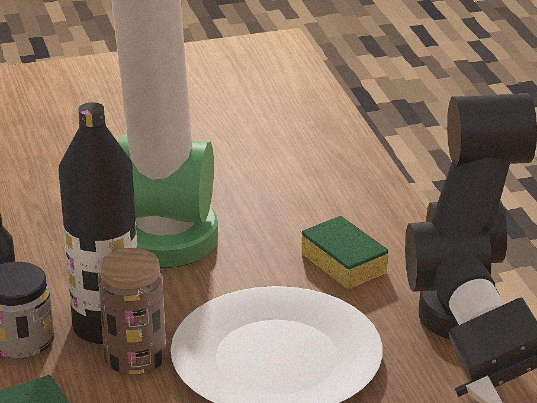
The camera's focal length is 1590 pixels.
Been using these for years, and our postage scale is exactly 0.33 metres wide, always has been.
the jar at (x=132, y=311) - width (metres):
0.08
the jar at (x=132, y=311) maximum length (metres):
0.16
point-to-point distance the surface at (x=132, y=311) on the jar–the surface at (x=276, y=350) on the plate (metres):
0.2
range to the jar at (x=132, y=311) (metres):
1.89
